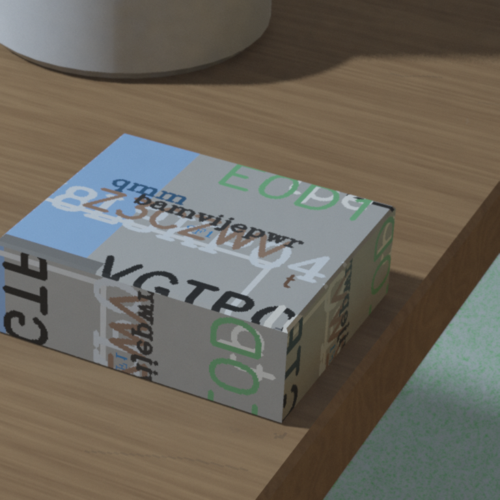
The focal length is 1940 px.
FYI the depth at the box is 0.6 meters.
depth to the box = 0.6 meters
